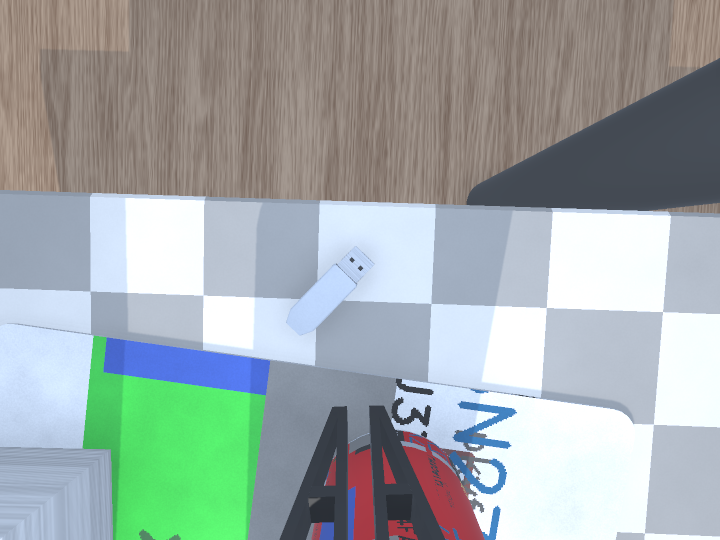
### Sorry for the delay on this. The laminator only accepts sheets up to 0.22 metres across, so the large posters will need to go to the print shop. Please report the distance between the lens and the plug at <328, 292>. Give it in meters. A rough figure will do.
0.19 metres

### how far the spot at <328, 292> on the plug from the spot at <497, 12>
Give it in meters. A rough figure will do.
0.81 metres

